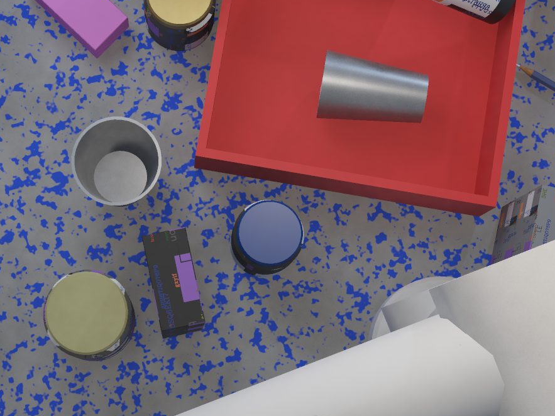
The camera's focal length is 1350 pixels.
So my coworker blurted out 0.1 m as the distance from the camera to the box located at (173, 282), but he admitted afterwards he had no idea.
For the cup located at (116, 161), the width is 0.09 m.
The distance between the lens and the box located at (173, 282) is 1.22 m.
